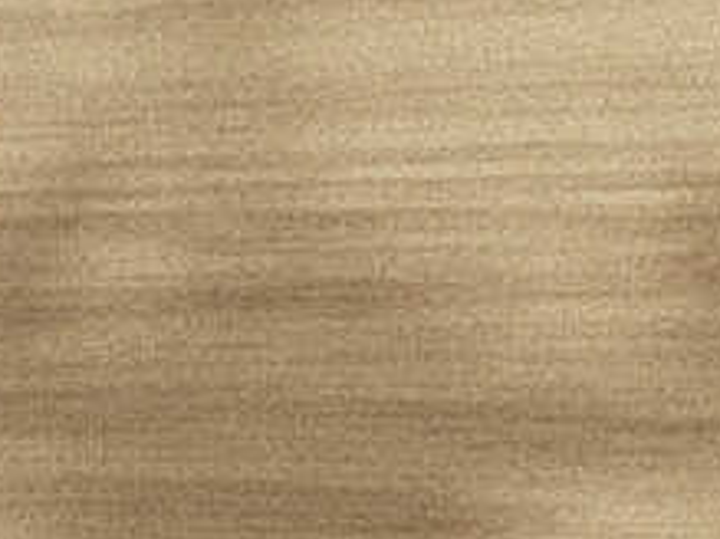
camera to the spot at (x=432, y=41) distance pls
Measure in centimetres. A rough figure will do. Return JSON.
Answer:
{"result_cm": 35}
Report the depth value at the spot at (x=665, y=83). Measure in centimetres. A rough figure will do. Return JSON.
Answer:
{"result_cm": 33}
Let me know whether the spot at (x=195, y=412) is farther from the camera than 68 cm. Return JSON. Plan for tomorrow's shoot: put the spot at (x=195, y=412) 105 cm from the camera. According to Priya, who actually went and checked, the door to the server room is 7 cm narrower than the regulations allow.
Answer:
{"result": false}
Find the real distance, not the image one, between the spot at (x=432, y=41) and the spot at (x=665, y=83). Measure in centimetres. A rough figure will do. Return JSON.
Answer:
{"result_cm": 7}
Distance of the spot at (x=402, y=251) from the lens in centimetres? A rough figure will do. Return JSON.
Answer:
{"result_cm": 36}
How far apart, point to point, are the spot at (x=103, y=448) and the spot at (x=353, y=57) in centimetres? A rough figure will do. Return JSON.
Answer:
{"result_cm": 15}
